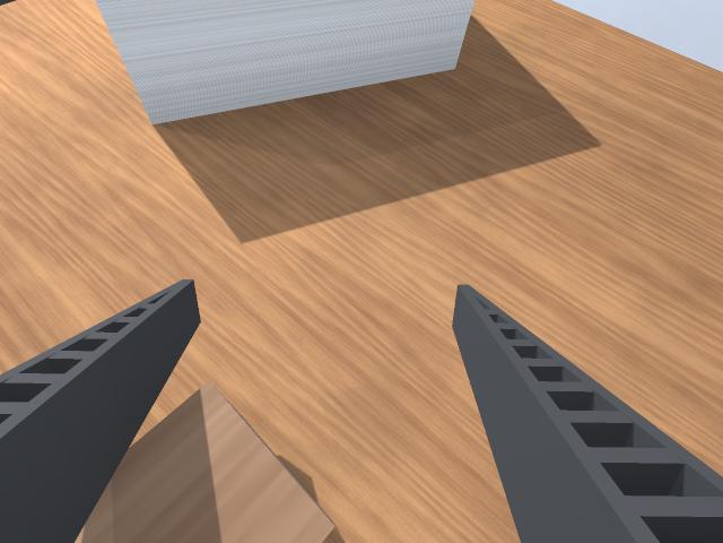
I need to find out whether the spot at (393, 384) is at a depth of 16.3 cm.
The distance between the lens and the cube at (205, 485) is 9.3 cm.
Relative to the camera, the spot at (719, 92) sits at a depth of 28.7 cm.
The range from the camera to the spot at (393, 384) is 15.8 cm.
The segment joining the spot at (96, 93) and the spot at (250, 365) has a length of 20.1 cm.
